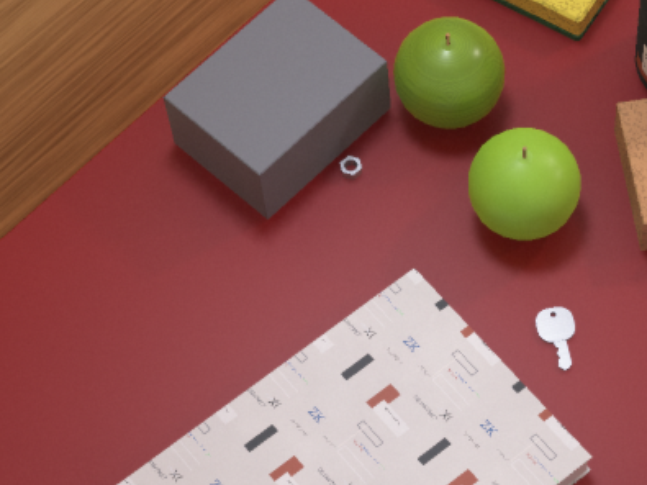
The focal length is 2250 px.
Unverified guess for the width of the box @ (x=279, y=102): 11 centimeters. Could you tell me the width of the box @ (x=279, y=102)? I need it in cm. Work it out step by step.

Distance from the camera: about 144.5 cm
Endpoints: (205, 168), (351, 34)
Apparent span = sqrt((351 - 205)^2 + (168 - 34)^2) = 198 px
Physical span = distance from the camera * apparent span / focal length = 144.5 * 198 / 2250 = 12.7 cm
